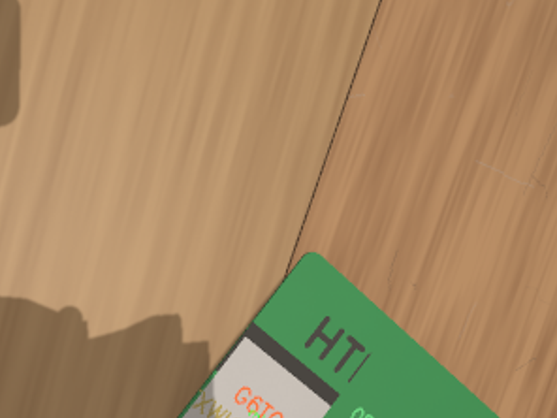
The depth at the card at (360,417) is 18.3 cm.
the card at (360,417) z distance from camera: 18.3 cm.
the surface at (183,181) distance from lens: 16.7 cm.
